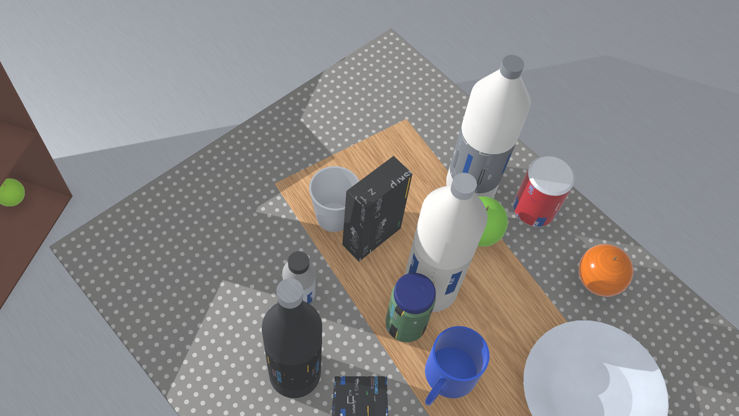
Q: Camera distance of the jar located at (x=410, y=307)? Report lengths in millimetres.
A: The jar located at (x=410, y=307) sits about 1042 millimeters away.
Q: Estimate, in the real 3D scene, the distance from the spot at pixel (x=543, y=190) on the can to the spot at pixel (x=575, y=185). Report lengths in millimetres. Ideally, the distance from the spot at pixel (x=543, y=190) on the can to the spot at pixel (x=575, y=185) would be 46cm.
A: They're about 1200 millimeters apart.
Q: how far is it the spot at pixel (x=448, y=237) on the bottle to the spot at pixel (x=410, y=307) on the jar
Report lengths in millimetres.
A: Approximately 130 millimeters.
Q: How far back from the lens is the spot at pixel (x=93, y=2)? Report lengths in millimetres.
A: 2554 millimeters from the camera.
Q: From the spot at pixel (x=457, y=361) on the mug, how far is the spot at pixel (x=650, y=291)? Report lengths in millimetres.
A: They're about 345 millimeters apart.
